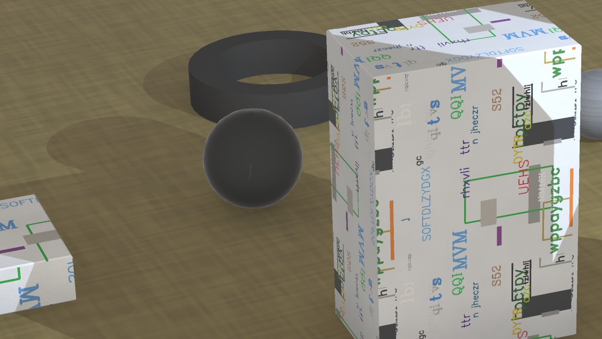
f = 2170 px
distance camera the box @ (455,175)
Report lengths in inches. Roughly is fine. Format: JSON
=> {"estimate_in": 41}
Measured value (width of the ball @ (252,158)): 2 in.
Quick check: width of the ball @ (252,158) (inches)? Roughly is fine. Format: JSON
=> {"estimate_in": 2}
